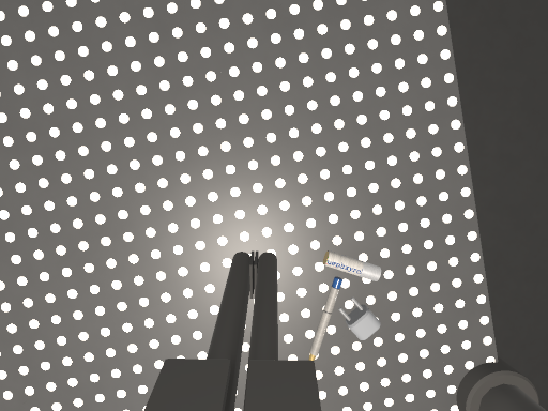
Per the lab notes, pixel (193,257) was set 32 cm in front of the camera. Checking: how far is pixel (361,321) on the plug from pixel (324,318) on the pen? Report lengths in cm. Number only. 3.9
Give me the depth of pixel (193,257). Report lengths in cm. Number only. 32
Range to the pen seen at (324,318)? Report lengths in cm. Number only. 31.8
